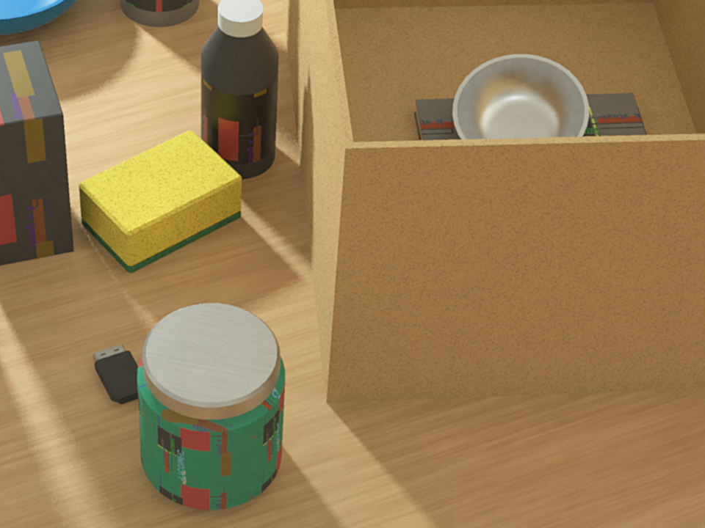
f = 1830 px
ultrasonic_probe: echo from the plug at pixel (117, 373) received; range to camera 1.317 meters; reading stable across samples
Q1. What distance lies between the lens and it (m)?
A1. 1.317

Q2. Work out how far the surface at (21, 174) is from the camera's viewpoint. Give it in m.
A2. 1.337

